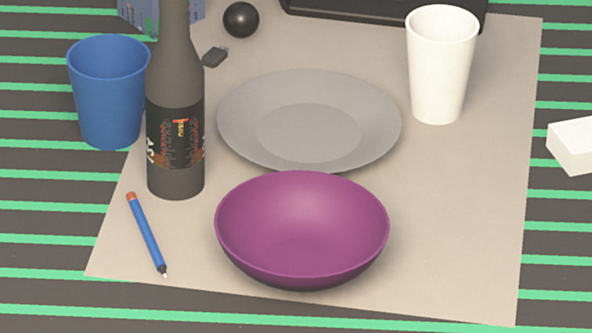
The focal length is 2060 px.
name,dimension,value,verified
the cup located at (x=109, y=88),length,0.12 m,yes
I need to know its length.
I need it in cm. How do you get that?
Real size = 12.0 cm (given)
Answer: 12.0 cm
